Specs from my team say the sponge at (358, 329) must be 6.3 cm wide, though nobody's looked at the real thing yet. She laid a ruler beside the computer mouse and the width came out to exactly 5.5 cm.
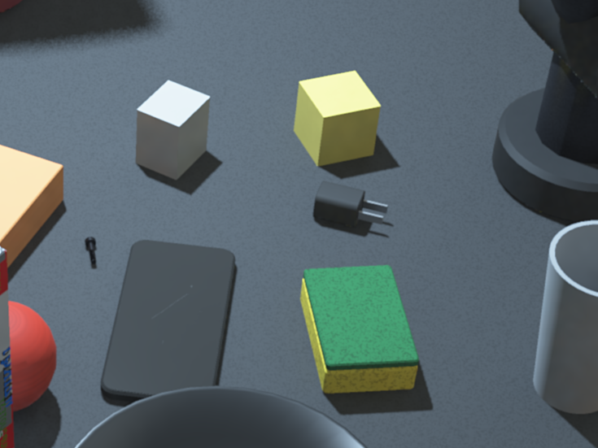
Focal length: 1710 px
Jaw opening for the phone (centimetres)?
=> 7.1 cm
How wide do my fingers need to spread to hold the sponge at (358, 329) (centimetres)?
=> 6.2 cm
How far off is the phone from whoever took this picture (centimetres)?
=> 110.8 cm
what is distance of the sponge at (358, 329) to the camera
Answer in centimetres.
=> 107.8 cm
